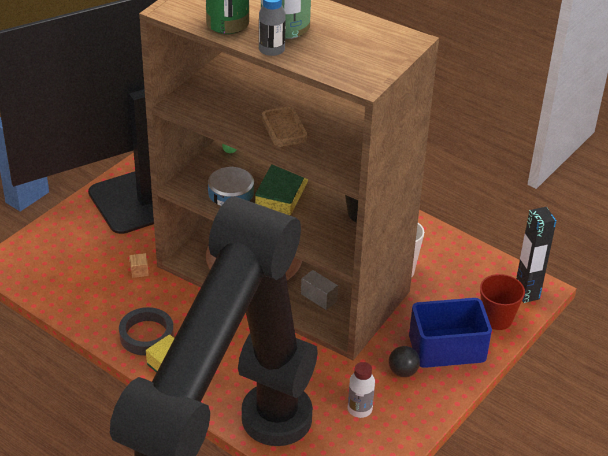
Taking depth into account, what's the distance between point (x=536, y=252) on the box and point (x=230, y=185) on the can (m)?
0.58 m
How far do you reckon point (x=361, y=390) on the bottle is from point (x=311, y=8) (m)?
0.66 m
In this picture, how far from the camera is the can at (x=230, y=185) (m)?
2.3 m
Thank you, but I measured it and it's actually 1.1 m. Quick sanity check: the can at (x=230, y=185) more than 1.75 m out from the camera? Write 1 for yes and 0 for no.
0
